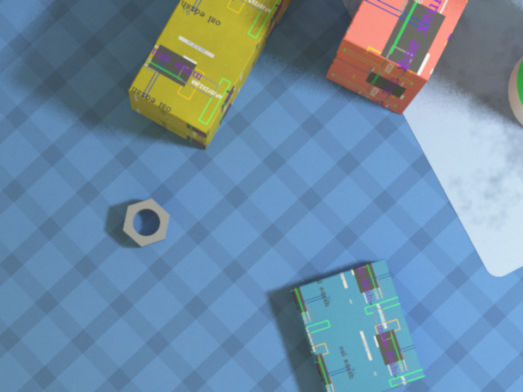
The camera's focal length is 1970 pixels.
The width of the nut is 0.03 m.
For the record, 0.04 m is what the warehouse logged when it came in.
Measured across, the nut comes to 0.04 m.
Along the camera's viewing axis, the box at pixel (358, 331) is 1.81 m out.
